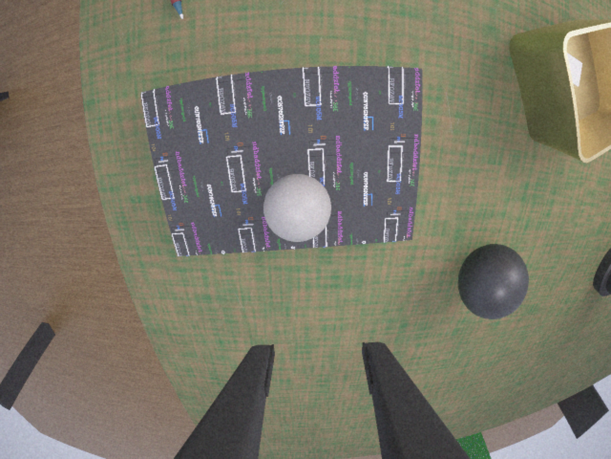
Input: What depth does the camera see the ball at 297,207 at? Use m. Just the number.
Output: 0.157
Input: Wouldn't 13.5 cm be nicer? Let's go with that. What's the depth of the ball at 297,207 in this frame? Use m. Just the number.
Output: 0.157
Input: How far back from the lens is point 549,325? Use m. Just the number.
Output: 0.323
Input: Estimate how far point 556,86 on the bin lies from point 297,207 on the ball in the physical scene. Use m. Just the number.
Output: 0.196
